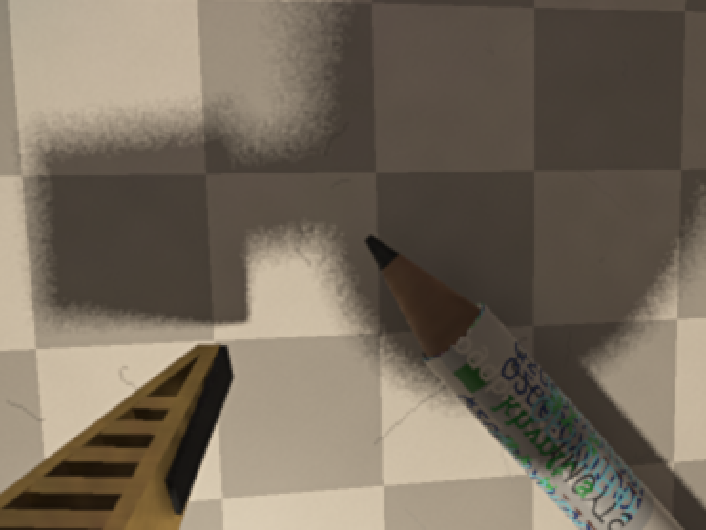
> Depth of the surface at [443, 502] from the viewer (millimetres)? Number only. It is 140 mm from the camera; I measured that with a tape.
140
